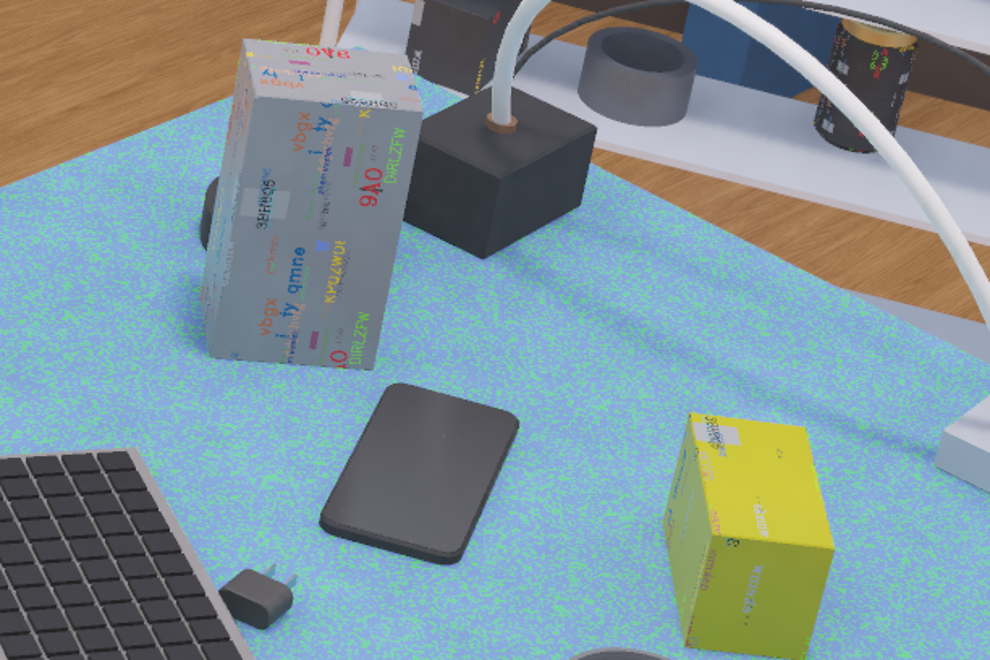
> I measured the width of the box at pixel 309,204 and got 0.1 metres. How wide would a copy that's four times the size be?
It works out to 0.4 metres.
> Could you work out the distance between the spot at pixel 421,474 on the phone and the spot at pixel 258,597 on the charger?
I get 0.17 metres.
